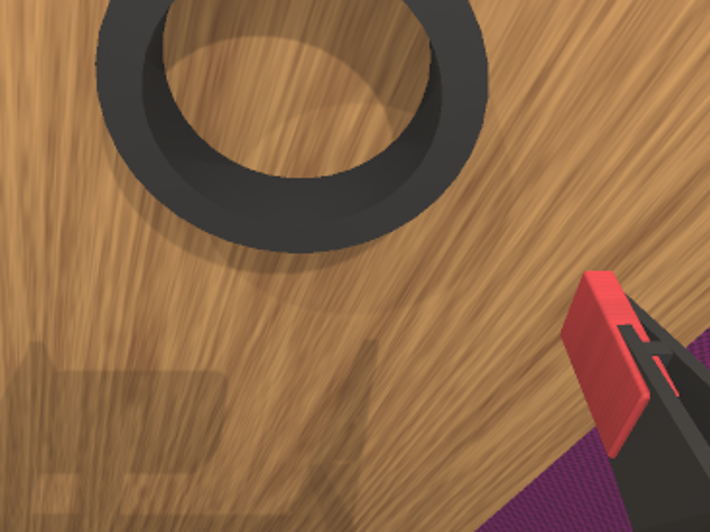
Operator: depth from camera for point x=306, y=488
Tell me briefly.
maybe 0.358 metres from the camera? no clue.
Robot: Around 0.336 metres.
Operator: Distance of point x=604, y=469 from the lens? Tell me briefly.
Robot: 2.215 metres, roughly.
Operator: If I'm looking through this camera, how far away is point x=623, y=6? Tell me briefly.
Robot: Around 0.158 metres.
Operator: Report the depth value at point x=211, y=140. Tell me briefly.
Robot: Somewhere near 0.182 metres.
